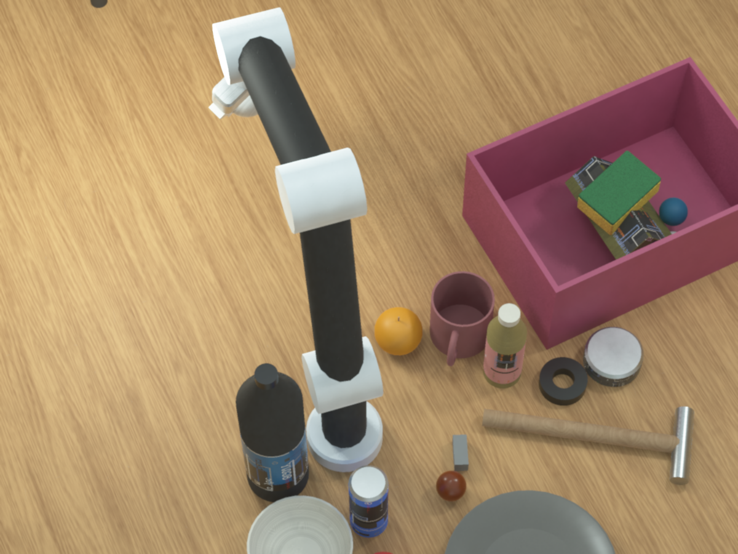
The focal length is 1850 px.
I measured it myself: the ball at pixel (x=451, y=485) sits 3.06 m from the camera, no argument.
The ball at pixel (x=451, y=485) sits 3.06 m from the camera.
